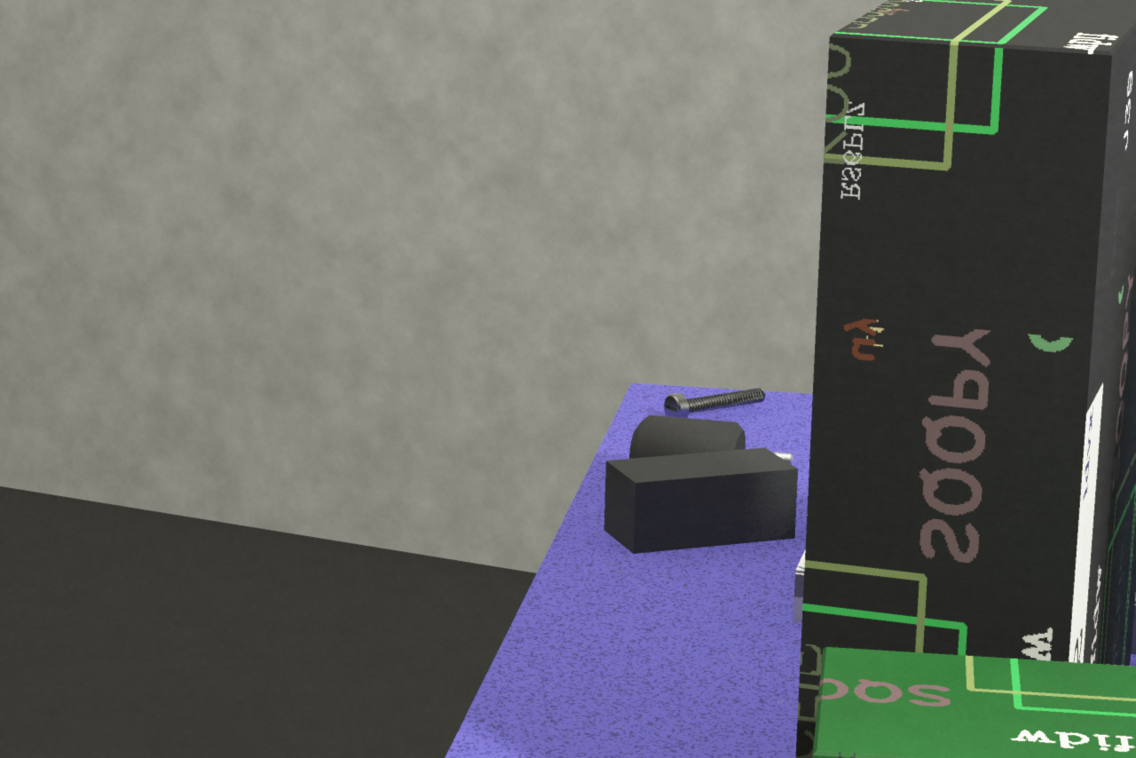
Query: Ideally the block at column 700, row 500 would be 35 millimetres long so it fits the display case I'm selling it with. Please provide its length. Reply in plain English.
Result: Roughly 66 millimetres.
